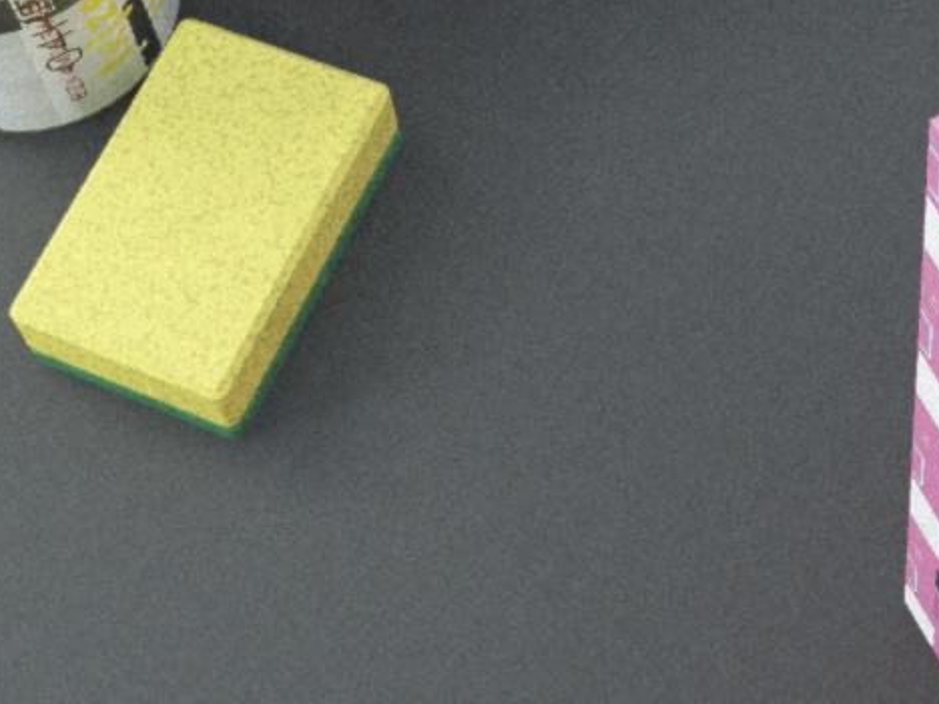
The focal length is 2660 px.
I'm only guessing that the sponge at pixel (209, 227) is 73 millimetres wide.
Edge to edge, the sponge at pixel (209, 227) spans 61 millimetres.
